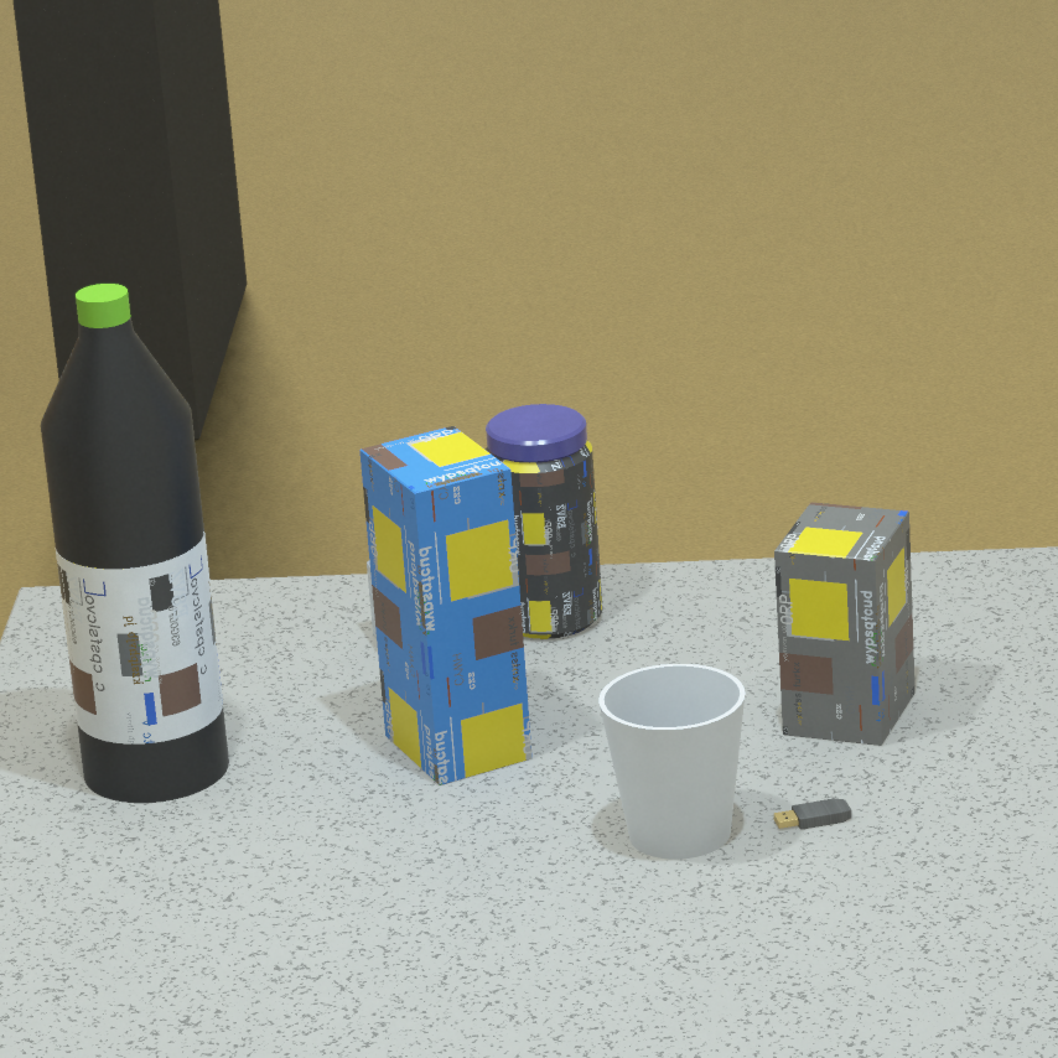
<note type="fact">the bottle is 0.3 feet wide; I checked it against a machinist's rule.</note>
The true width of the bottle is 0.3 feet.
